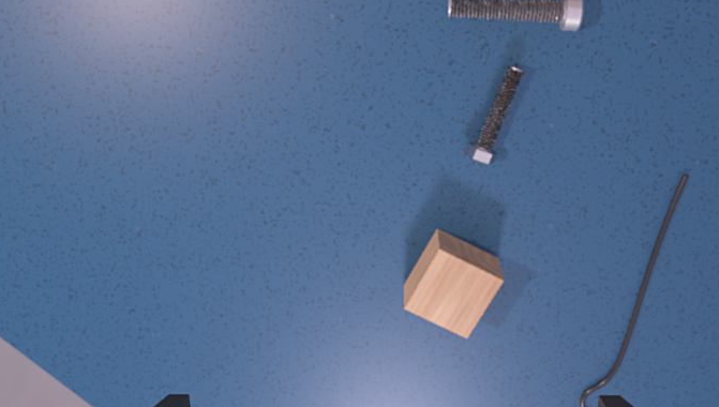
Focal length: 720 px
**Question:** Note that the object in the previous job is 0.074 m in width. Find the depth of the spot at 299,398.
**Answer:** The distance between the lens and the spot at 299,398 is 0.474 m.

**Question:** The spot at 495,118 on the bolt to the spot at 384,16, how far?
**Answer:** The distance from the spot at 495,118 on the bolt to the spot at 384,16 is 0.082 m.

